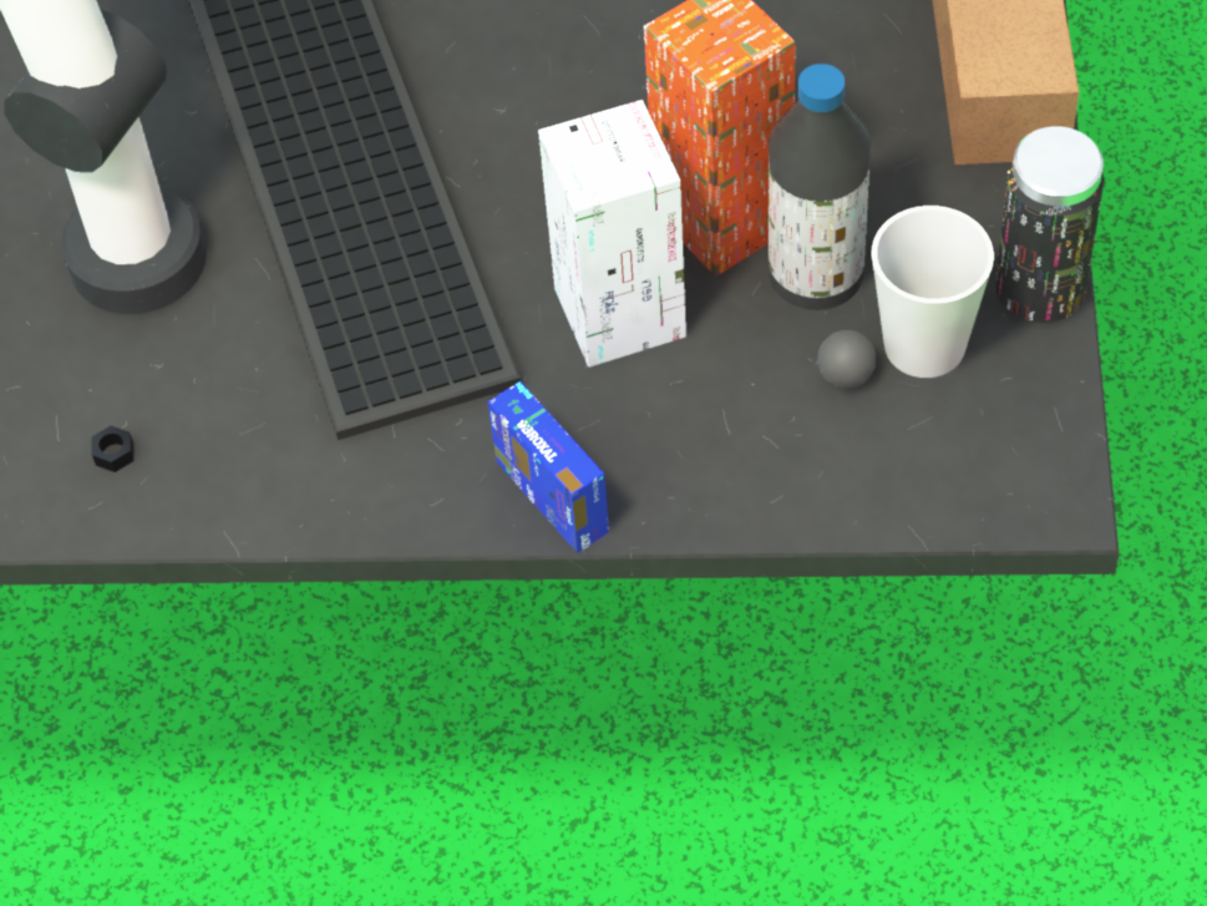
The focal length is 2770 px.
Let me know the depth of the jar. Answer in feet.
6 ft

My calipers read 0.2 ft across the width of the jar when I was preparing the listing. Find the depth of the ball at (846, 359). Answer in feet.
6.1 ft

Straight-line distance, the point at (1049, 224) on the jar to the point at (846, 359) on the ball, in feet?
0.5 ft

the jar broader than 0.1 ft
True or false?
true

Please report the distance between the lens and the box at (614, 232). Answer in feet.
5.9 ft

